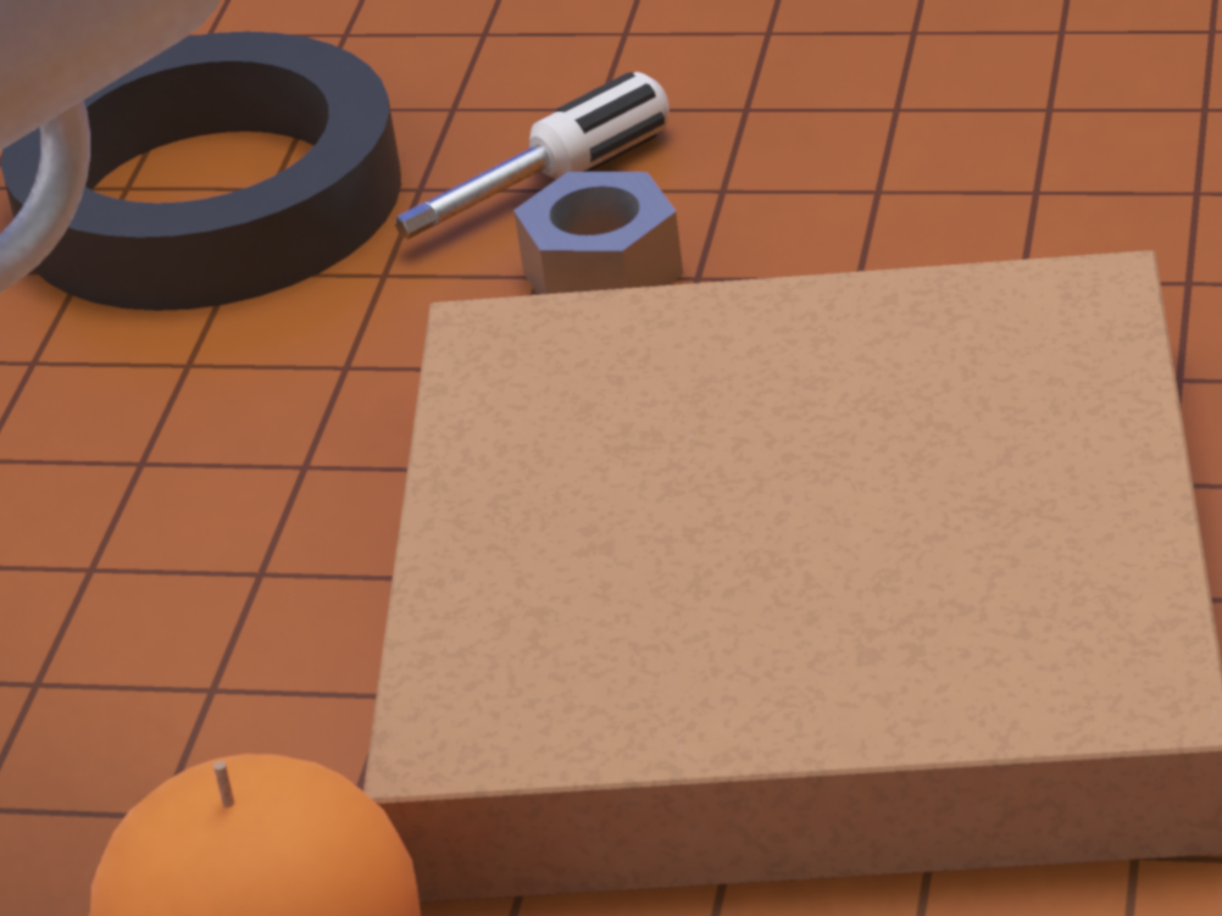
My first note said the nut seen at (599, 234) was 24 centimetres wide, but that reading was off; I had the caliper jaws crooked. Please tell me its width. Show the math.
Depth ≈ 93.2 cm
Opposite edges: (518, 236), (677, 224)
Size in pixels = √((677 - 518)² + (236 - 224)²) = 159 px
Focal length ≈ 3500 px
Actual size = depth × size in pixels / focal length = 93.2 × 159 / 3500 = 4.2 cm
